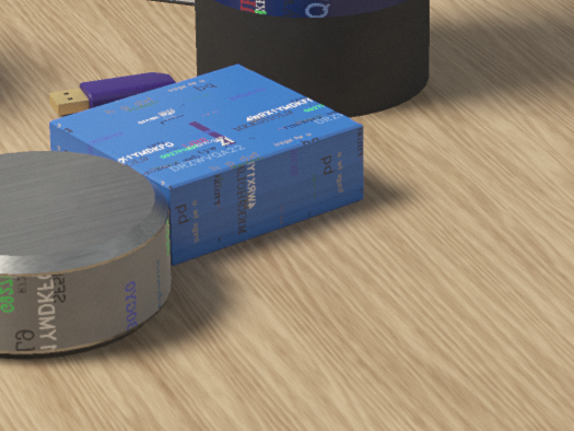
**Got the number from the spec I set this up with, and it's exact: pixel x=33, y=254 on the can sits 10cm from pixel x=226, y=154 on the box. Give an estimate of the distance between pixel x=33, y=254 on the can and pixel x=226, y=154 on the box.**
10cm

